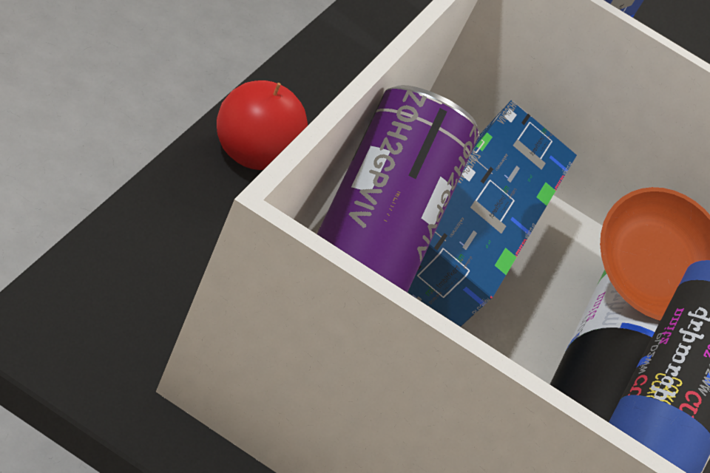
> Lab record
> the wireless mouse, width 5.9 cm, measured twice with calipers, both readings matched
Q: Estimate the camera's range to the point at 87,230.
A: 75.8 cm
